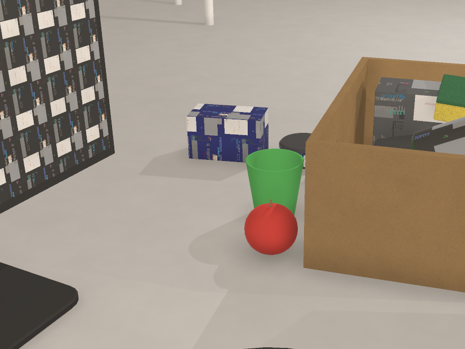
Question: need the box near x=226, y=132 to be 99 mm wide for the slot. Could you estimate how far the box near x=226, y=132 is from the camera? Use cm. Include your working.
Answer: Physical size ≈ 9.6 cm
Opposite edges: (225, 160), (229, 105)
Size in the image = √((229 − 225)² + (160 − 105)²) = 55 px
Focal length ≈ 670 px
Distance = focal length × physical size / size in the image = 670 × 9.6 / 55 = 116.9 cm
